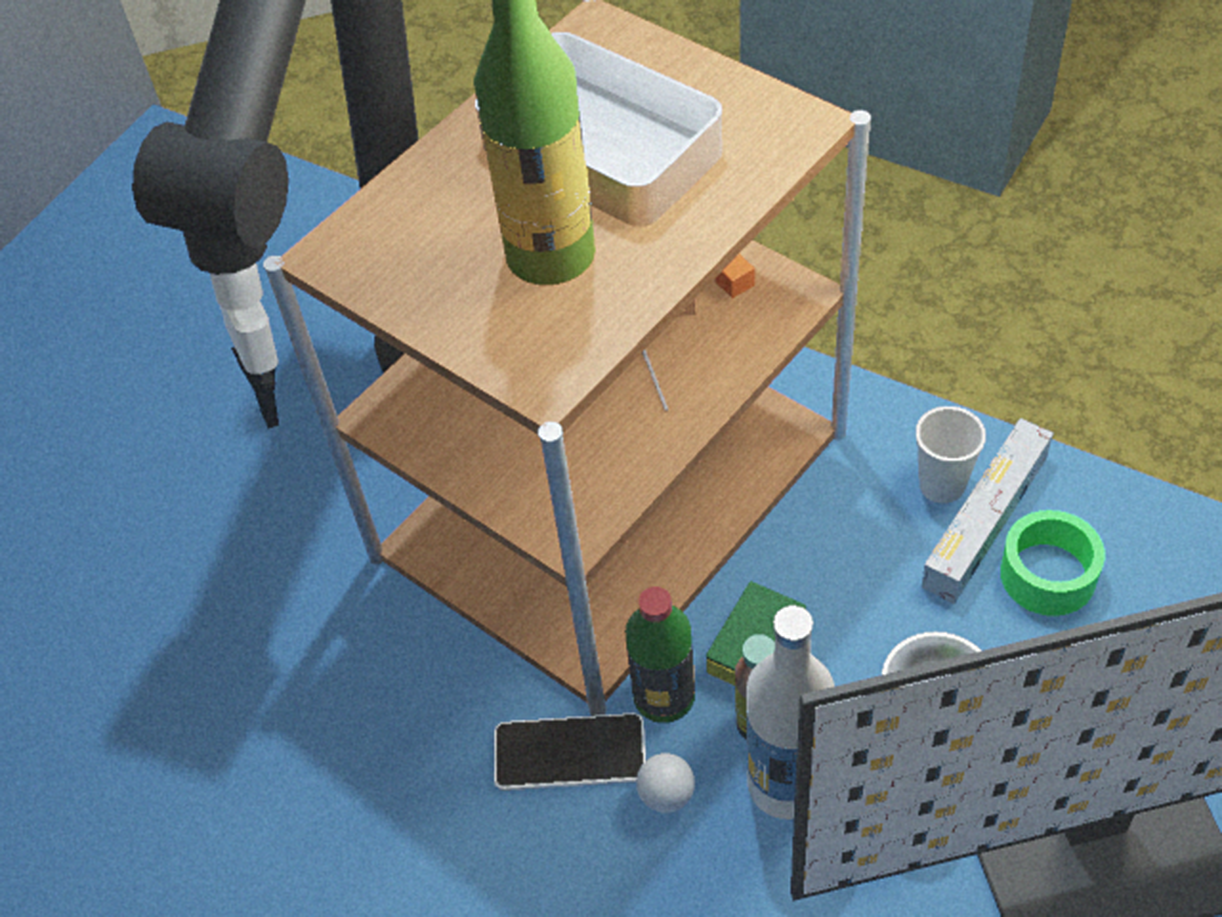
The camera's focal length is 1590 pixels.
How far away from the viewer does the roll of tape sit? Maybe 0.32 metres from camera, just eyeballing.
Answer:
~1.64 metres.
